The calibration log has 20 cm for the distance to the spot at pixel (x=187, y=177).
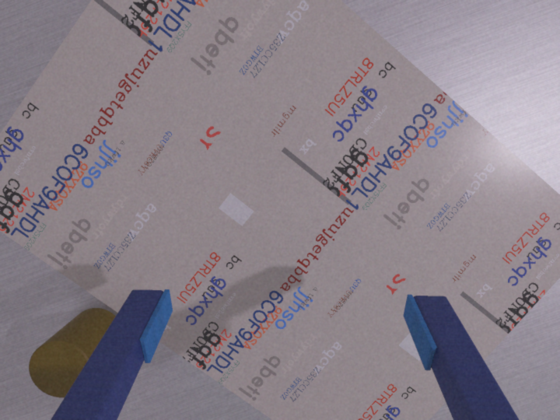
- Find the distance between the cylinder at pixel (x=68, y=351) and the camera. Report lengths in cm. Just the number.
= 17.2
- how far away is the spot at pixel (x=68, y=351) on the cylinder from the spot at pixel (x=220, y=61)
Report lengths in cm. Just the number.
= 16.4
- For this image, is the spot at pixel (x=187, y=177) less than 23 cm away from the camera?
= Yes
